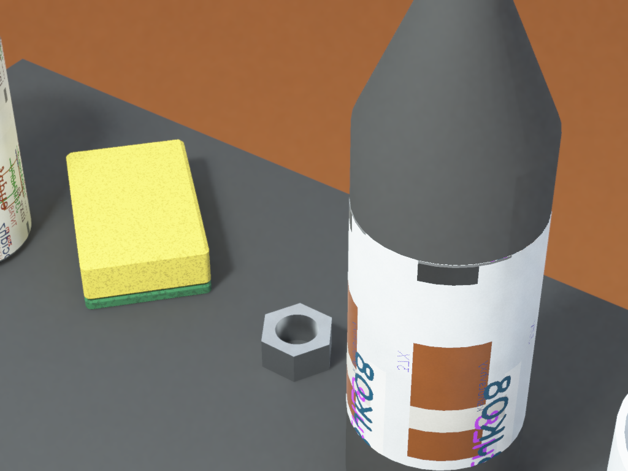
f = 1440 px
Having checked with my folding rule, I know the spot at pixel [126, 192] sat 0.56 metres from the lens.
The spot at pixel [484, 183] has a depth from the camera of 0.369 metres.
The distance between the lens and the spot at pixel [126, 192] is 0.56 metres.
